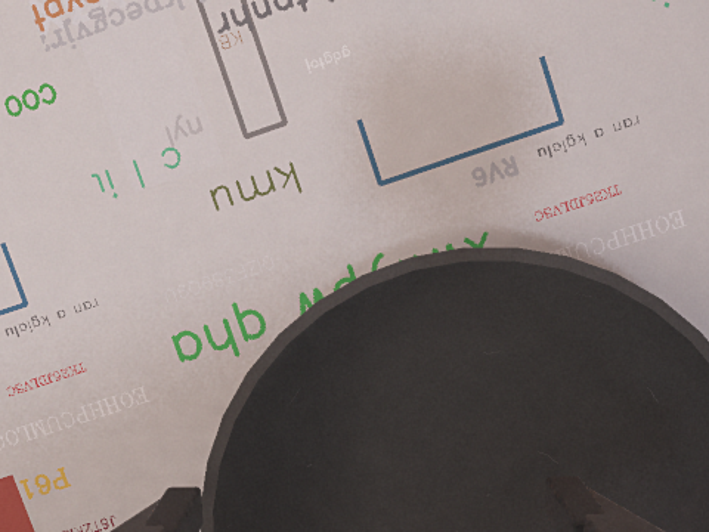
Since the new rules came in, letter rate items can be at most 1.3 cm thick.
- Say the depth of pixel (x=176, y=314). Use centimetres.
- 21.3 cm
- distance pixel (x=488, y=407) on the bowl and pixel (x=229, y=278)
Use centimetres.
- 8.1 cm
